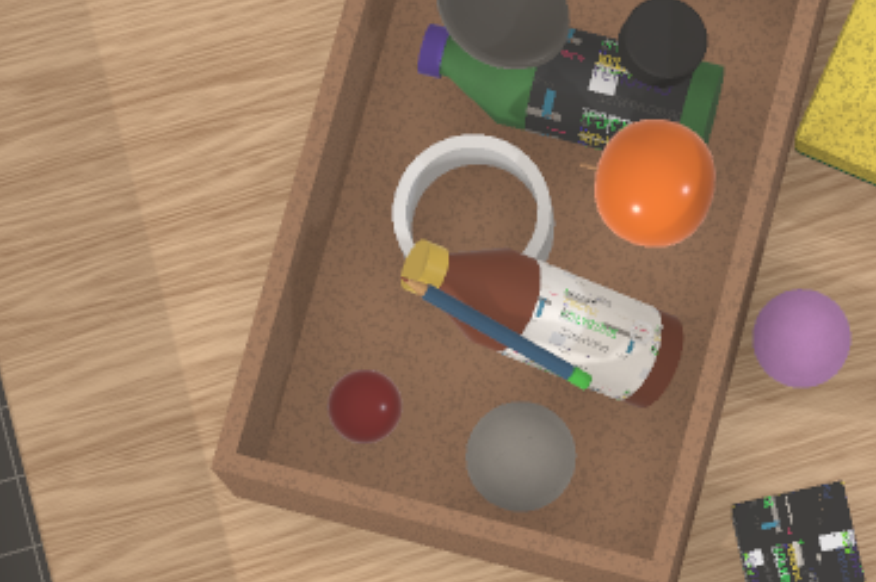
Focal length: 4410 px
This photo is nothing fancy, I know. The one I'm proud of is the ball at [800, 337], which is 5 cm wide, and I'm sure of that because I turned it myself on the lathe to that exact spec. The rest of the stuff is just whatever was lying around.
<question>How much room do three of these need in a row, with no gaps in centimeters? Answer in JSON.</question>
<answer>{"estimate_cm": 15}</answer>
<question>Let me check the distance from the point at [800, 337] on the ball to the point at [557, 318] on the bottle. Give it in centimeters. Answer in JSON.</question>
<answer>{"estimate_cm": 13}</answer>
